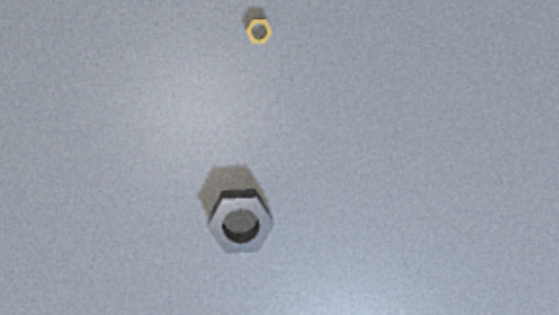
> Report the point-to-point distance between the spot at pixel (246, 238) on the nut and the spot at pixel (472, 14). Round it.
14 cm
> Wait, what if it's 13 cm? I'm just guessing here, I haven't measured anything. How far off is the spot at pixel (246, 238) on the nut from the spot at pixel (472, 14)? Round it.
14 cm
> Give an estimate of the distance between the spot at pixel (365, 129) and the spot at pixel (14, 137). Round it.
15 cm
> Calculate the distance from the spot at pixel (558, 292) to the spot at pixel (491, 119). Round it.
10 cm
